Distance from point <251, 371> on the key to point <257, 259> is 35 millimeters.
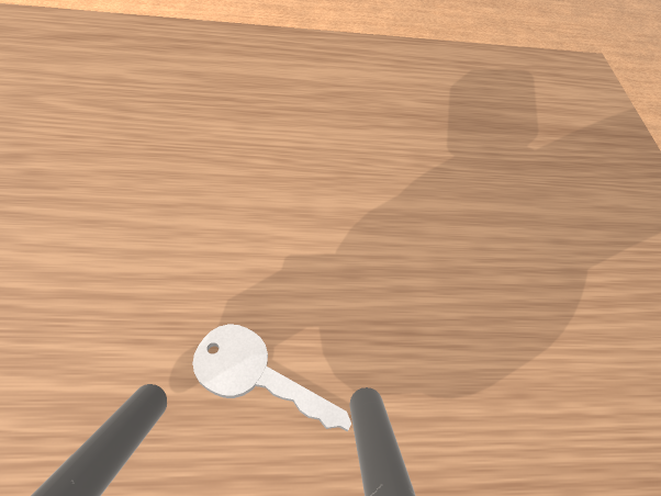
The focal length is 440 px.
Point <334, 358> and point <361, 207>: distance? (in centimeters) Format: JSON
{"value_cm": 5.3}
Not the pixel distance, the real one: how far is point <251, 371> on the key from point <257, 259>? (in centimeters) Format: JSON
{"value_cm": 3.5}
